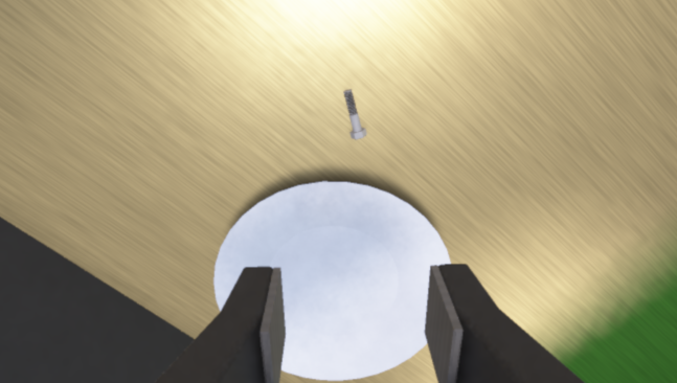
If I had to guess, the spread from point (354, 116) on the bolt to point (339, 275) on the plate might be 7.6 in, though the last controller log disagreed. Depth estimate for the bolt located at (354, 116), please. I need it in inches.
~11.7 in
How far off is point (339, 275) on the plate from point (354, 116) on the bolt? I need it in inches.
~4.9 in
